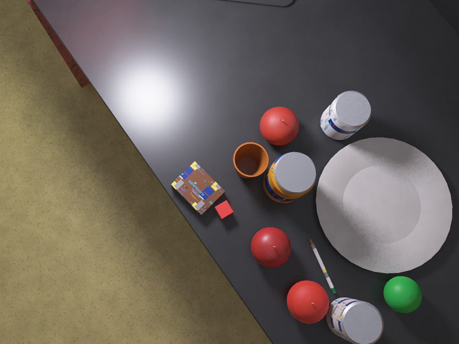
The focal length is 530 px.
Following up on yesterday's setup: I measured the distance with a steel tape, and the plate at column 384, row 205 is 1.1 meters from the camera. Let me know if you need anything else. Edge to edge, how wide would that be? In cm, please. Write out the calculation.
Distance = 110.0 cm (from the question)
Edges: (334, 155), (433, 255)
Apparent size = √((433 − 334)² + (255 − 155)²) = 141 px
Real size = distance × apparent size / focal length = 110.0 × 141 / 530 = 29.3 cm
